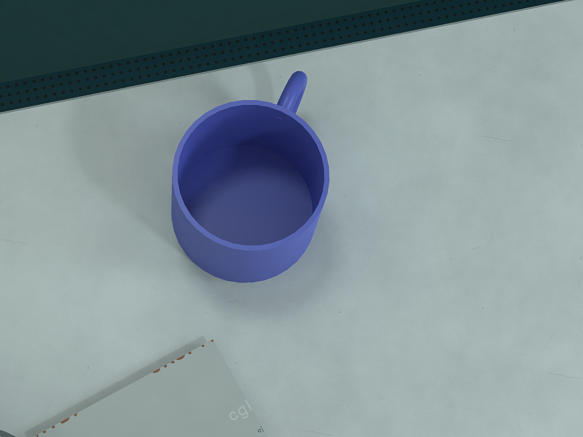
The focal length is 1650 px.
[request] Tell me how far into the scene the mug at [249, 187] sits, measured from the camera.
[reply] I'd say 103.9 cm.
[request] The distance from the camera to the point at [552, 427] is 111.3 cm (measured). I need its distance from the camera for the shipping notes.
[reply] 111.3 cm, going by the figure you gave.
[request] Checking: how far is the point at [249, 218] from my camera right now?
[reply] 113.1 cm from the camera.
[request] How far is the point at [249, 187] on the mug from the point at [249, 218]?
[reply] I get 2.2 cm.
